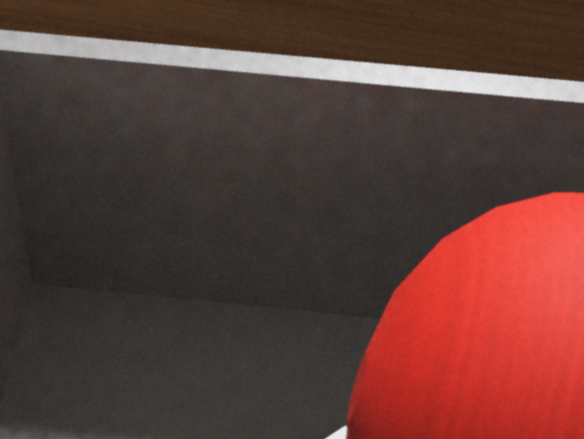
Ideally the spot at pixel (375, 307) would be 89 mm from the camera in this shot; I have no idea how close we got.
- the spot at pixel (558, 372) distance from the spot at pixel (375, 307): 139 mm
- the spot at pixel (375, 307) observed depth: 389 mm
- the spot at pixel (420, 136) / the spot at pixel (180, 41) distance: 119 mm
